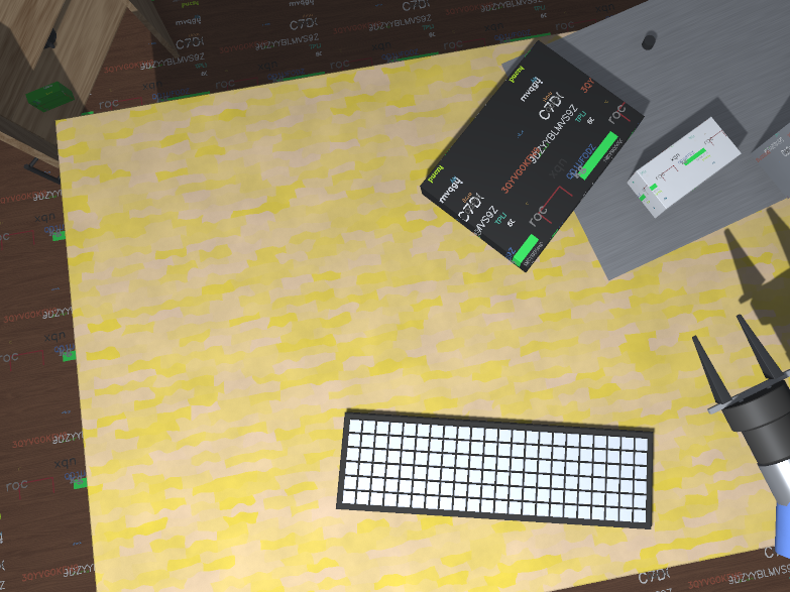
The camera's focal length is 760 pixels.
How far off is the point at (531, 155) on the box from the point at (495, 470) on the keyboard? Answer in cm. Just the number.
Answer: 44.5
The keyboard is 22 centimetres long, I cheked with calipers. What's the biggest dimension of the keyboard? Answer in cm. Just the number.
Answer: 22
